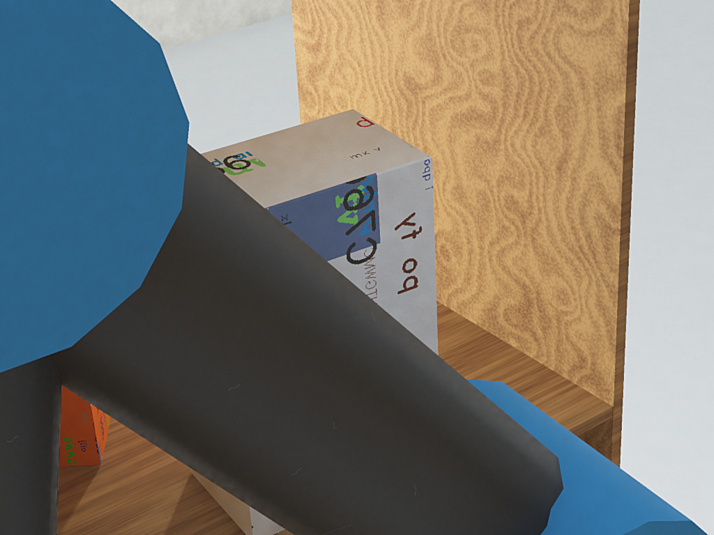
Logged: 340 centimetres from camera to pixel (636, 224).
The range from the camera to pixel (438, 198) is 77 centimetres.
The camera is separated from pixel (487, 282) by 76 centimetres.
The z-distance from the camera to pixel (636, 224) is 340 centimetres.
